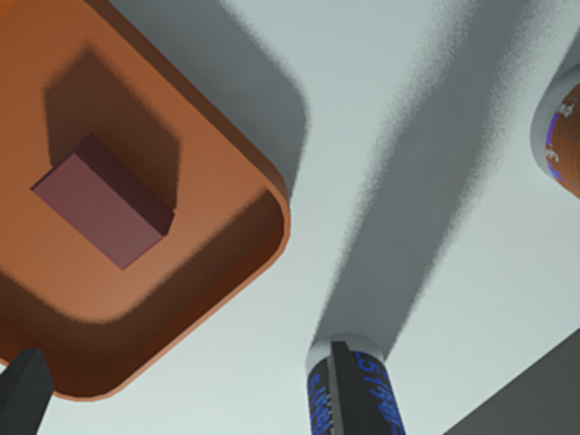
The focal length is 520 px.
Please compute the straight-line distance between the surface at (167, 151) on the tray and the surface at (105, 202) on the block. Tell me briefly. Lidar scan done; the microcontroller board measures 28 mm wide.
It's about 36 mm.
